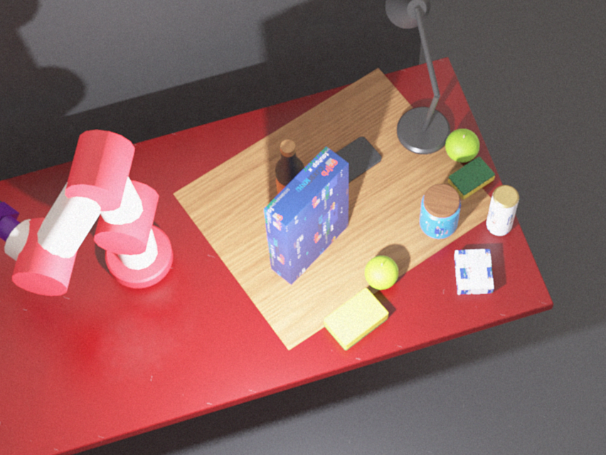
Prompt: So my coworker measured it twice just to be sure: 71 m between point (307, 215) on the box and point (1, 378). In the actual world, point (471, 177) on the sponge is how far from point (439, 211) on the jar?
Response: About 17 centimeters.

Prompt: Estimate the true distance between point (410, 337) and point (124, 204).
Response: About 64 centimeters.

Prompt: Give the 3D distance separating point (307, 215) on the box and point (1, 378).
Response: It looks closer to 71 centimeters, so I'd double-check that 71 m.

